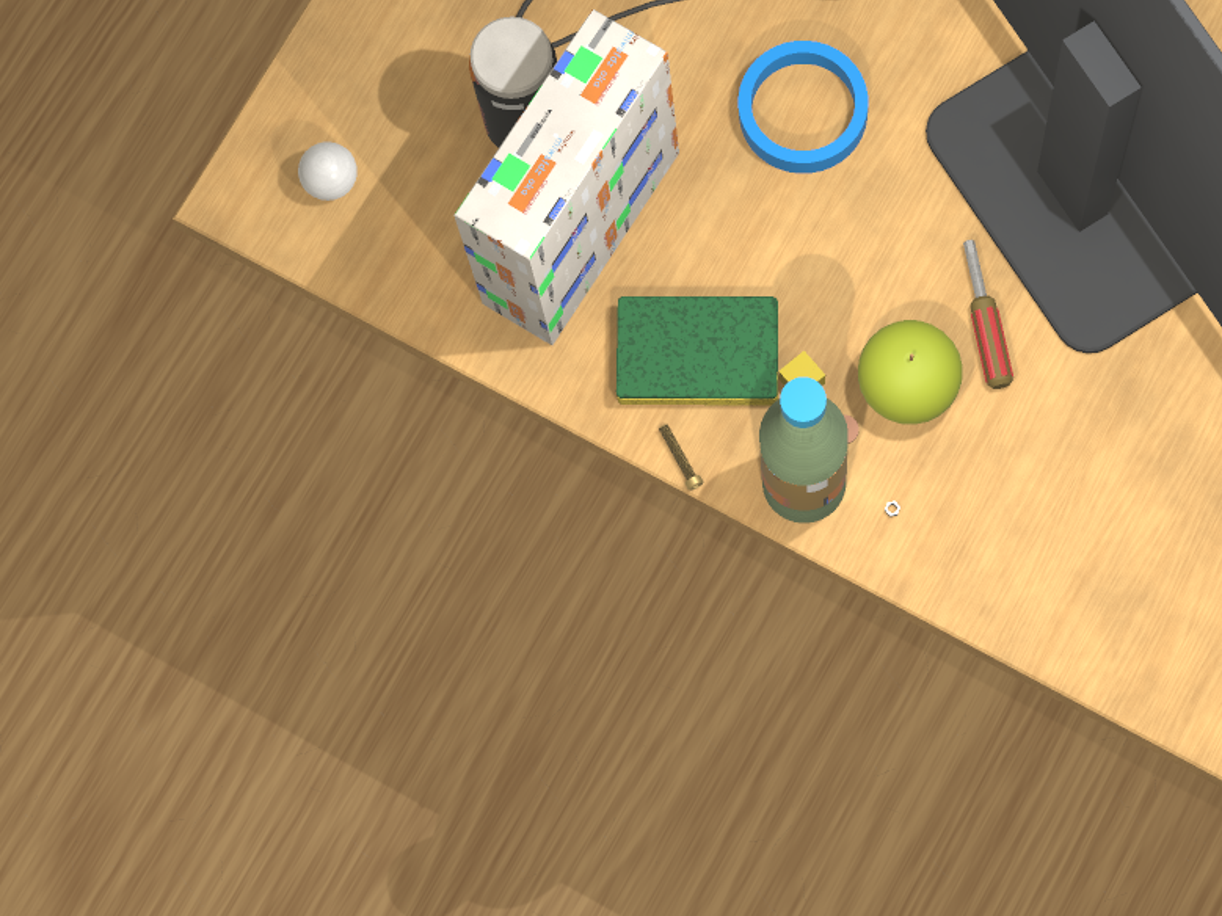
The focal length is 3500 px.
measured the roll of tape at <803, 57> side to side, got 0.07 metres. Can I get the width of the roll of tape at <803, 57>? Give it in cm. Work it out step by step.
Real size = 7.0 cm (your figure)
So the width is 7.0 cm.
